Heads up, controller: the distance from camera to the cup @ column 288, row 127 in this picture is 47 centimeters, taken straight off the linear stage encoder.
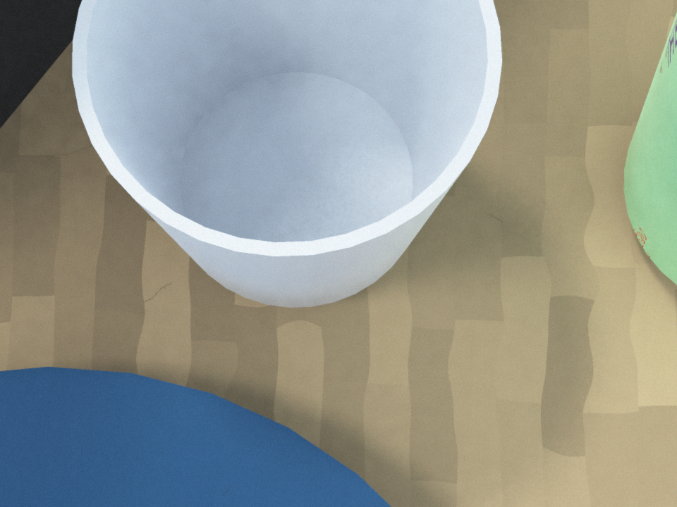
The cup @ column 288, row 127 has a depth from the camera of 47 centimeters.
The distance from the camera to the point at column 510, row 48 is 48 centimeters.
